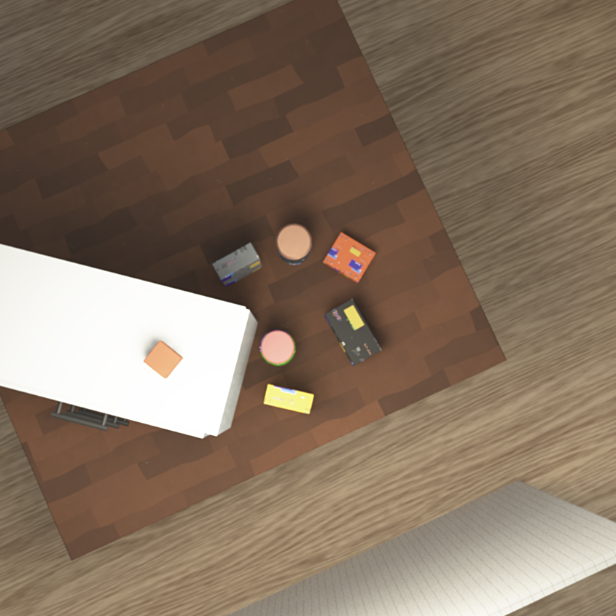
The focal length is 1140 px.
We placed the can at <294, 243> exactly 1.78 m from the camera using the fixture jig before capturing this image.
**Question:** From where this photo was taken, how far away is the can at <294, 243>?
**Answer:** 1.78 m.

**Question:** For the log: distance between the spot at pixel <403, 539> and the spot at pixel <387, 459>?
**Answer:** Roughly 0.17 m.

